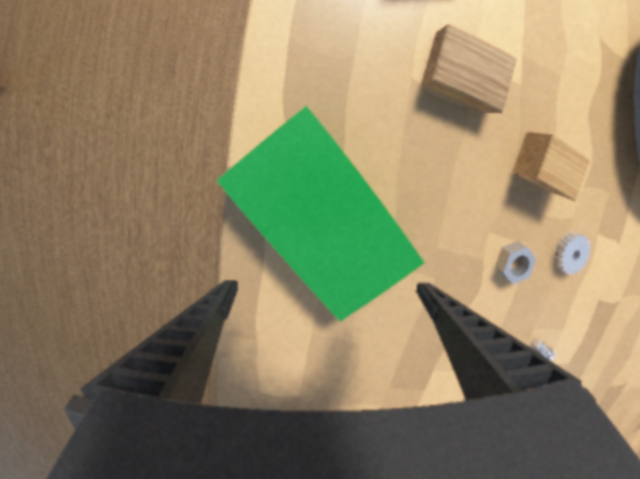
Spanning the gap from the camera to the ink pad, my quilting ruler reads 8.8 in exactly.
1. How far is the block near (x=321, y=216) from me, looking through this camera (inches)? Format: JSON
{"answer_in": 7}
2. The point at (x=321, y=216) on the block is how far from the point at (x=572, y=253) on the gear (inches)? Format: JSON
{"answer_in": 8}
